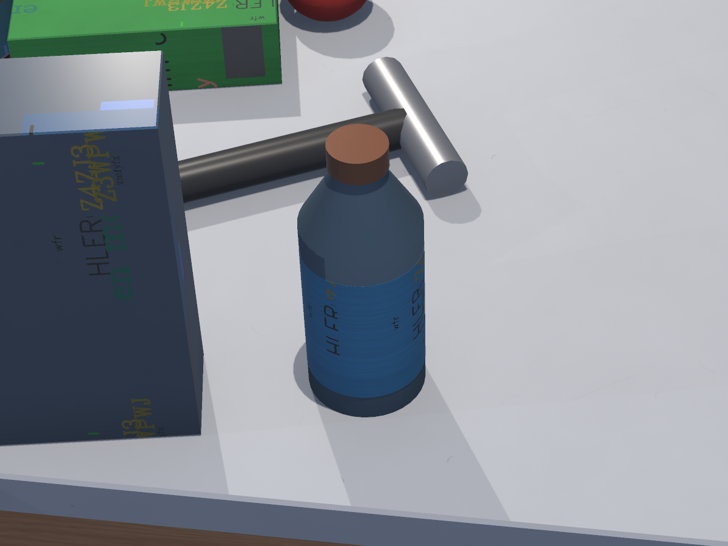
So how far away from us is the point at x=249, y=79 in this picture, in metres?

~1.107 metres

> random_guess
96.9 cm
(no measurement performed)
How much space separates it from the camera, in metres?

~1.107 metres

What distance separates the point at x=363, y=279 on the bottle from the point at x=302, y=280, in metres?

~0.043 metres

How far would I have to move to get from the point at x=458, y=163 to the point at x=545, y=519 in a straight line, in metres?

~0.249 metres

